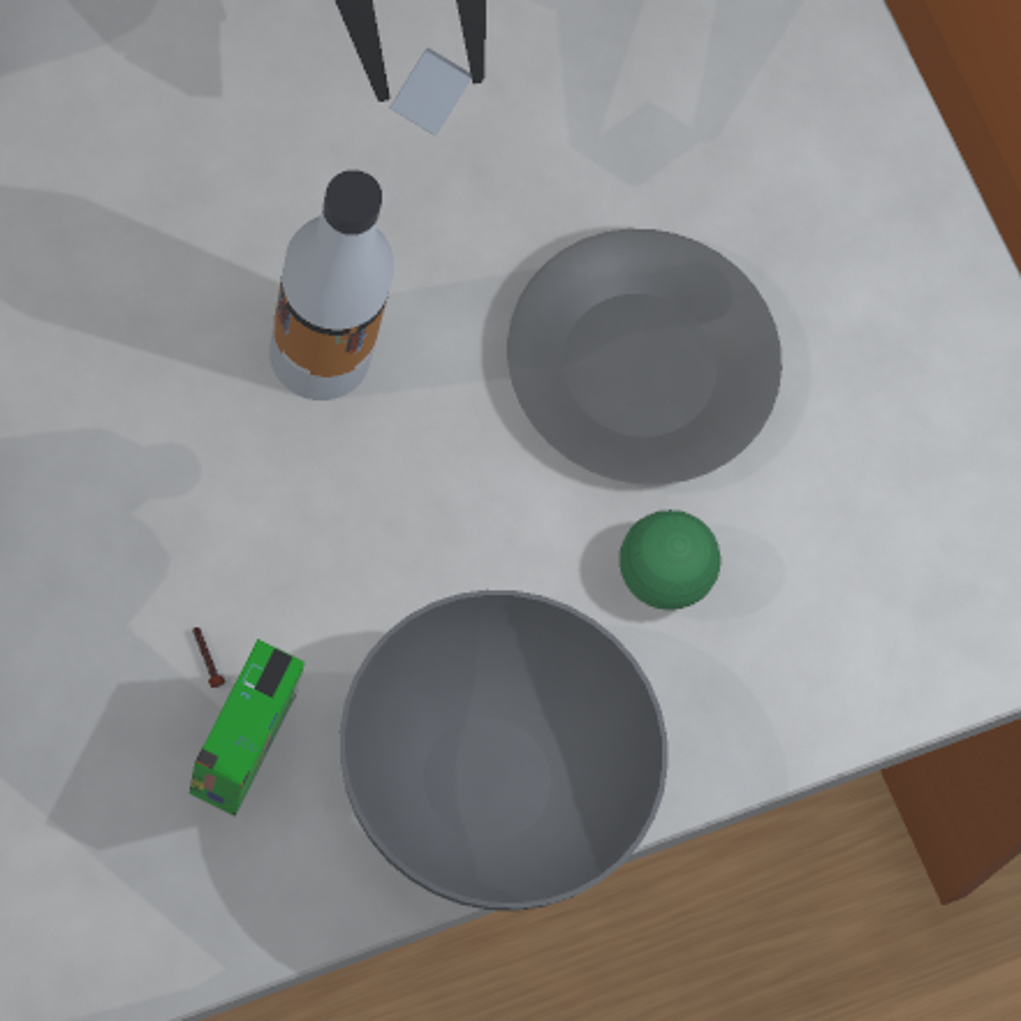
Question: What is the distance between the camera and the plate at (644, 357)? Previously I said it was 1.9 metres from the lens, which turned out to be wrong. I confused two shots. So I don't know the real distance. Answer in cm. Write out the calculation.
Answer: Physical span ≈ 15.9 cm
Edges: (508, 356), (781, 356)
Apparent span = 781 − 508 = 273 px
Focal length ≈ 3440 px
Depth = focal length × physical span / apparent span = 3440 × 15.9 / 273 = 200.4 cm
